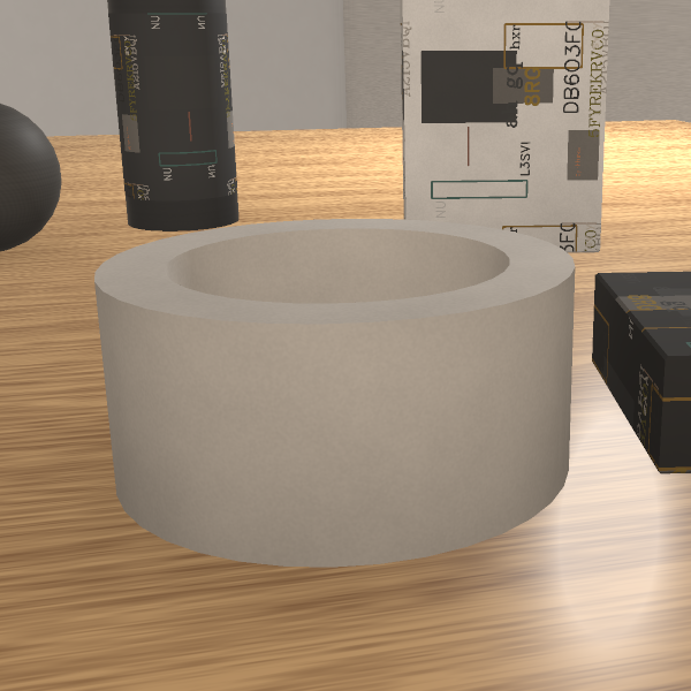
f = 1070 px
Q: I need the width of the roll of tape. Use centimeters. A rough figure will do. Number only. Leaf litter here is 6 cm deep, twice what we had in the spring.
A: 10
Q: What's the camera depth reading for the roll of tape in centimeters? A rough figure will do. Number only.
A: 19
